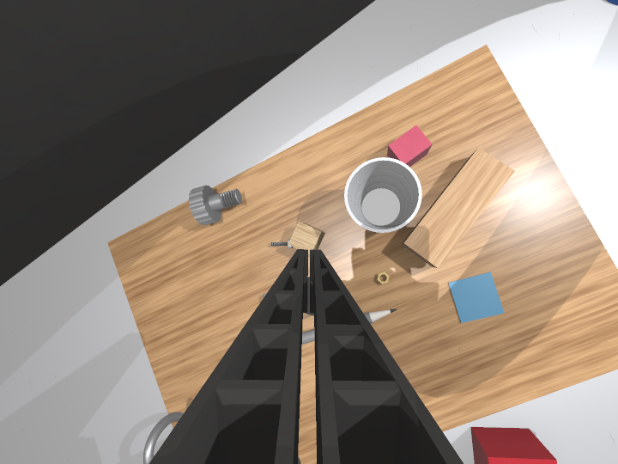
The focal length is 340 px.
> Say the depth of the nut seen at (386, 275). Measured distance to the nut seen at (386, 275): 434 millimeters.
434 millimeters
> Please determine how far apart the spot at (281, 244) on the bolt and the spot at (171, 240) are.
approx. 174 millimeters
